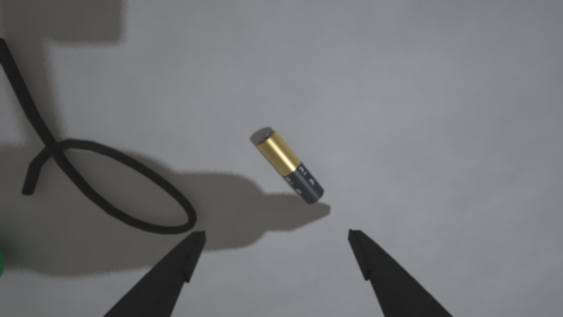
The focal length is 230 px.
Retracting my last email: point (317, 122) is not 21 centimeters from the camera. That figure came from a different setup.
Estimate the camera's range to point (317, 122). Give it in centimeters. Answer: around 14.1 centimeters
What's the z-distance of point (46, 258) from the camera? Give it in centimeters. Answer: around 17.3 centimeters
